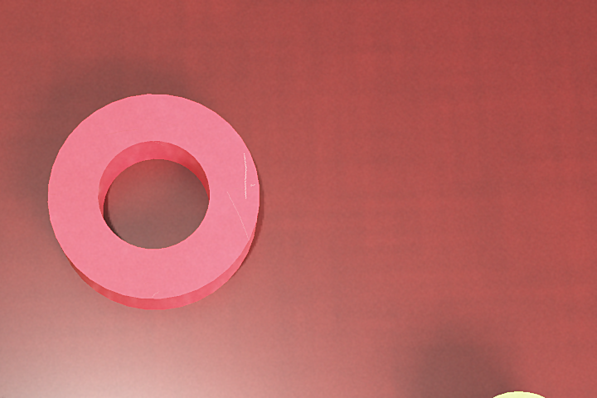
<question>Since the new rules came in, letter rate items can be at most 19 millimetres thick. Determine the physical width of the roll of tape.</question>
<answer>about 60 millimetres</answer>
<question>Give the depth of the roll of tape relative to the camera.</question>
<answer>about 385 millimetres</answer>
